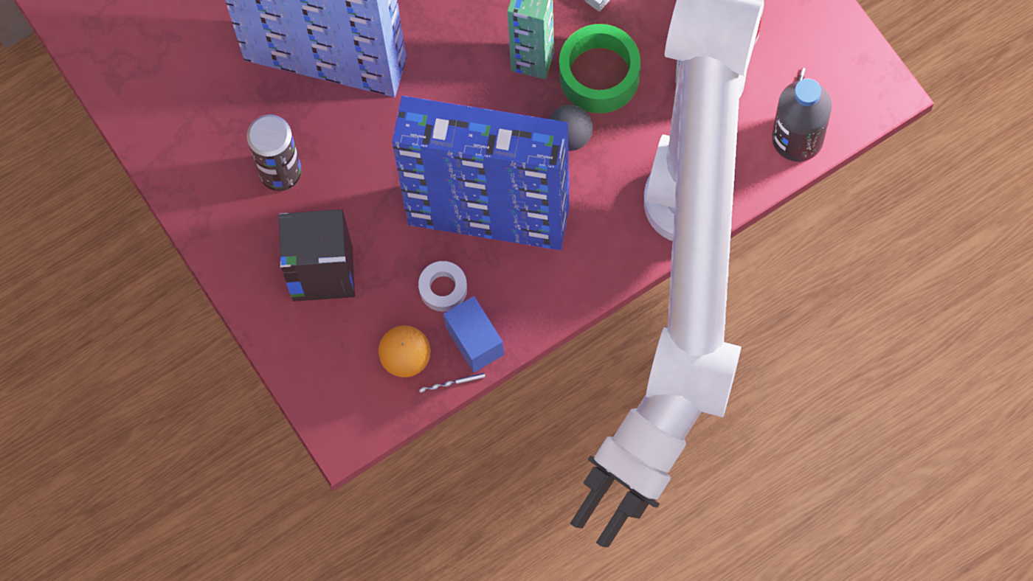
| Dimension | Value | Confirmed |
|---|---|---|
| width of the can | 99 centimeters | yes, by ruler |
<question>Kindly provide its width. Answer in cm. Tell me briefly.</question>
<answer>About 5 centimeters, going by the photo. Is 99 centimeters a typo?</answer>
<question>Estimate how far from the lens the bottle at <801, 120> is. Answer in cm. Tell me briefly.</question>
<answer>It's roughly 321 centimeters from the lens.</answer>
